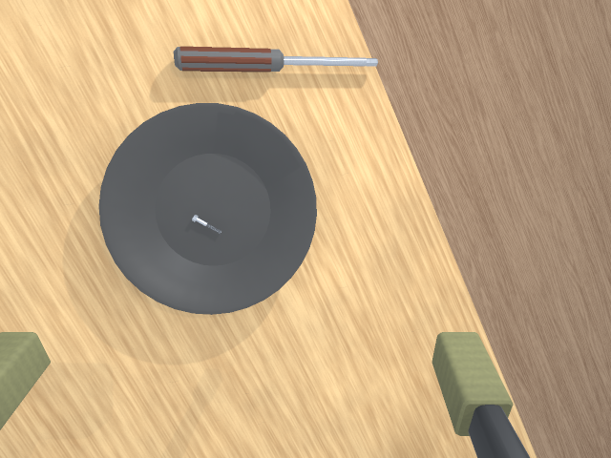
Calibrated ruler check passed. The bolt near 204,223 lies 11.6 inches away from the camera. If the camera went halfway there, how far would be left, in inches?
5.8 inches

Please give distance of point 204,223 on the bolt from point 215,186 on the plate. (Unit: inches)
1.2 inches

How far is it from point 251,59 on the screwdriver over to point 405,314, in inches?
9.8 inches

